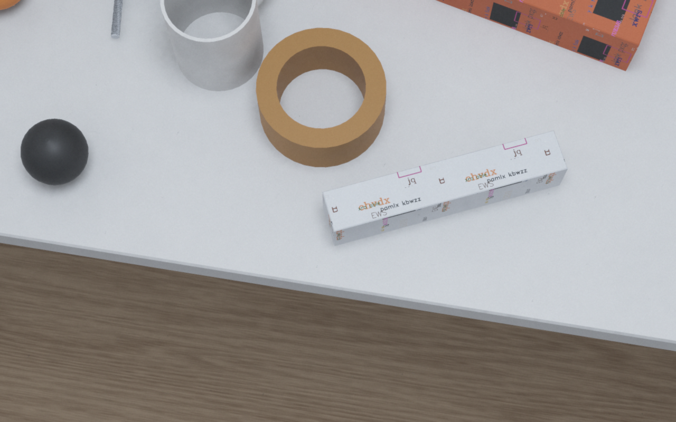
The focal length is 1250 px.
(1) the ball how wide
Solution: about 5.6 cm
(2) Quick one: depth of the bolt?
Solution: about 112.7 cm
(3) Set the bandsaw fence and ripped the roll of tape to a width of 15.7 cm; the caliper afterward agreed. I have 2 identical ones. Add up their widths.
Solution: 31.4 cm
